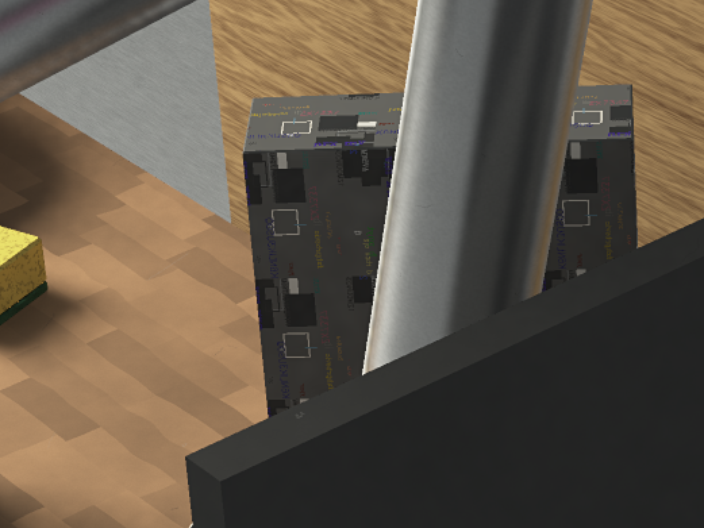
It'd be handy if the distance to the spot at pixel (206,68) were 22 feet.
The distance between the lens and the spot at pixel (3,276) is 6.9 feet.
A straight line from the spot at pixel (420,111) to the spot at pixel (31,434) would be 2.2 feet long.
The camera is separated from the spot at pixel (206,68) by 13.8 feet.
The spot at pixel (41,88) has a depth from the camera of 13.7 feet.
